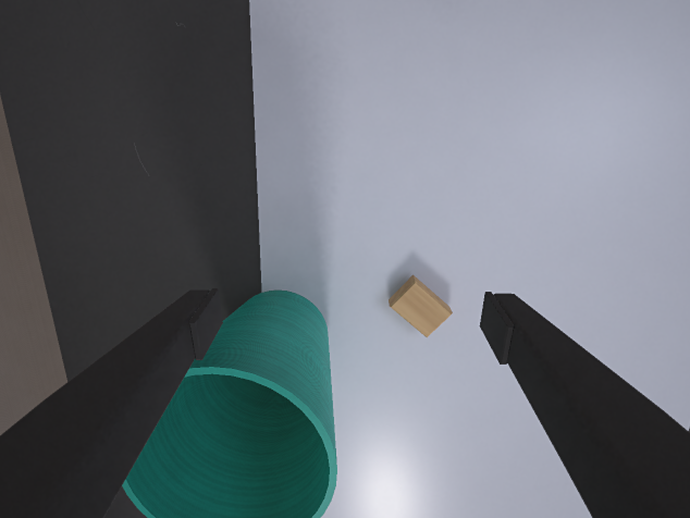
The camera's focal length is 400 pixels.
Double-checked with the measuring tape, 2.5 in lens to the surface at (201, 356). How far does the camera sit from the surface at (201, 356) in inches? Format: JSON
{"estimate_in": 2.5}
